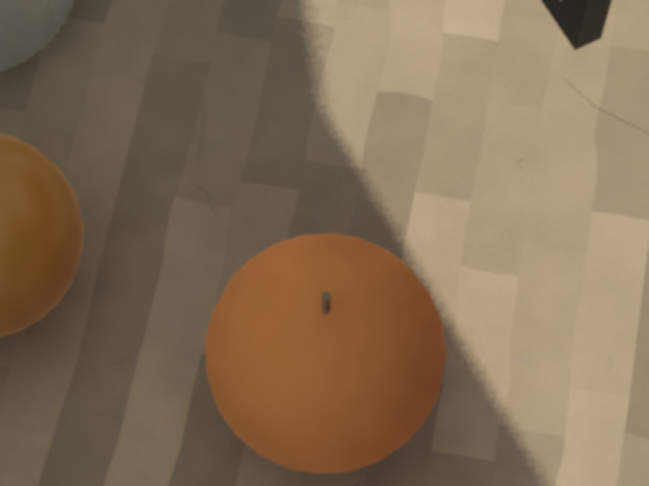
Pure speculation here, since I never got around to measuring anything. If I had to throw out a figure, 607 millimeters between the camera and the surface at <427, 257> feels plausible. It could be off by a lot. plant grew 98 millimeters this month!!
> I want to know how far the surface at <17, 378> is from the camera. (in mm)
The depth is 510 millimeters.
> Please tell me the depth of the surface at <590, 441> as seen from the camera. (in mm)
502 millimeters or so.
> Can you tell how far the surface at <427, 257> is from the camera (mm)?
Approximately 528 millimeters.
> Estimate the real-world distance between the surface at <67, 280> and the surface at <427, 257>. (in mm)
About 115 millimeters.
